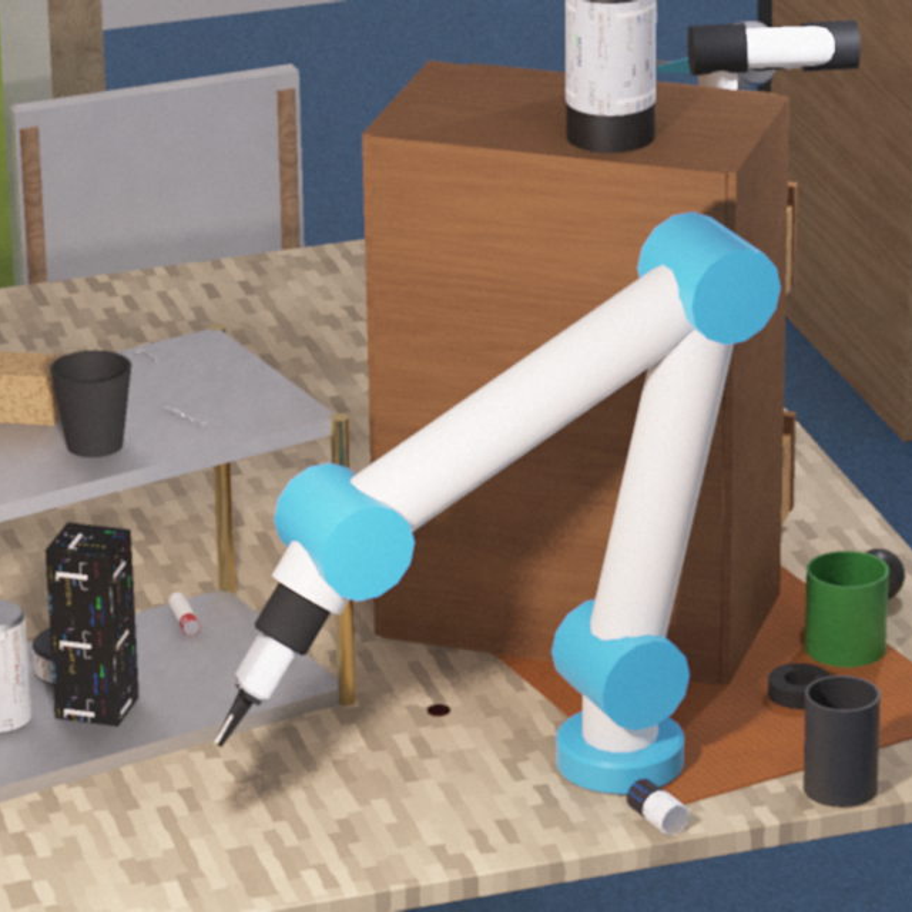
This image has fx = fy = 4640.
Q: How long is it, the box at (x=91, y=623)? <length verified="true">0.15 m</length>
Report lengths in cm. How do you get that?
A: True span ≈ 15.0 cm (given)
No estimate is needed, so the answer is 15.0 cm.
